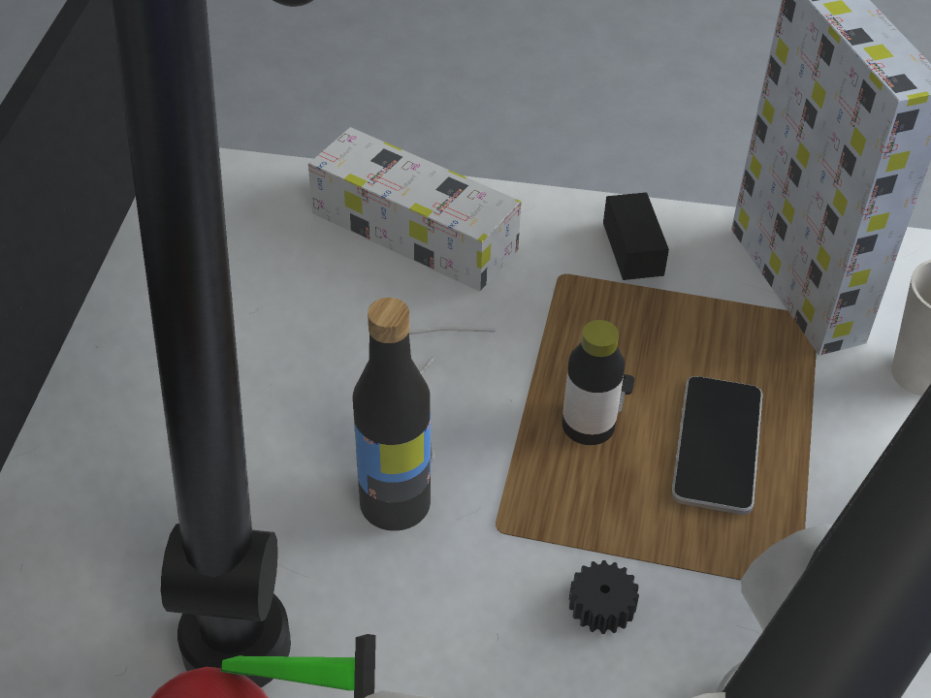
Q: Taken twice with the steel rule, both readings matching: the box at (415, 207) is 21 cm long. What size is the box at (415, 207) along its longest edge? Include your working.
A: True span = 21.0 cm (from the question)
Answer: 21.0 cm
